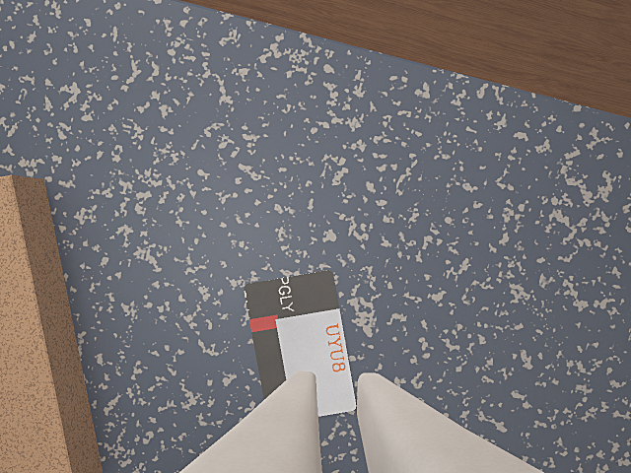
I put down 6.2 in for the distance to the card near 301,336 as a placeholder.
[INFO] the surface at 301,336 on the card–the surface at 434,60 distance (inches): 34.6
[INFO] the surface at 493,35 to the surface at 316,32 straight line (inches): 14.8
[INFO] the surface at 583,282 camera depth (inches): 10.8
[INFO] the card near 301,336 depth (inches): 10.9
